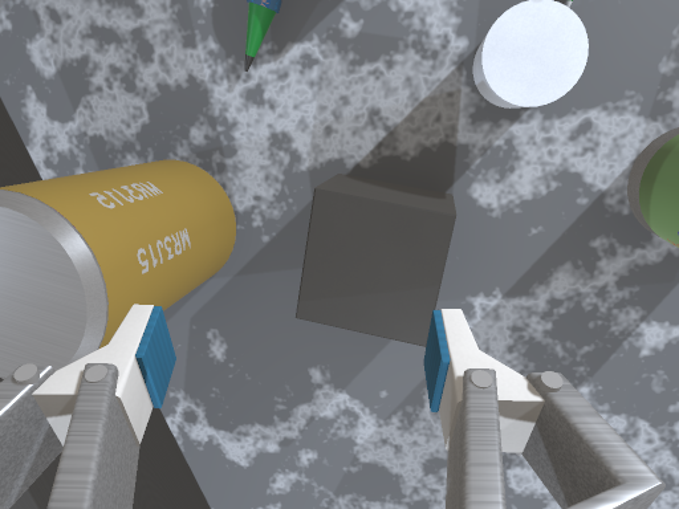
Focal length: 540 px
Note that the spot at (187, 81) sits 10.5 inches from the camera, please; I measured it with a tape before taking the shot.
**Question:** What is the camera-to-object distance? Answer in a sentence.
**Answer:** You said it's 10.5 inches.

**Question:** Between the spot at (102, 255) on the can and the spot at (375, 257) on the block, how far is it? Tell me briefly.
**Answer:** 3.9 inches

